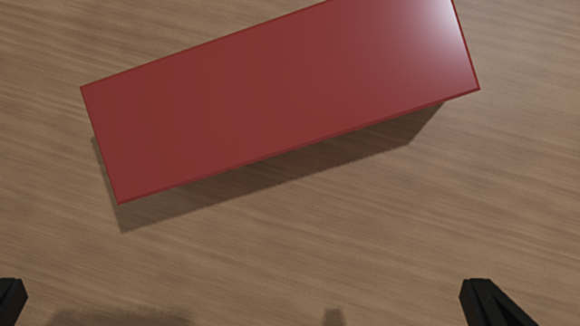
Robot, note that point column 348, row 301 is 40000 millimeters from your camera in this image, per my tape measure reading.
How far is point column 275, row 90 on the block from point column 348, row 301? 126 millimeters.
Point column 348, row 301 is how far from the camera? About 272 millimeters, going by the photo. Is 40000 millimeters a typo?
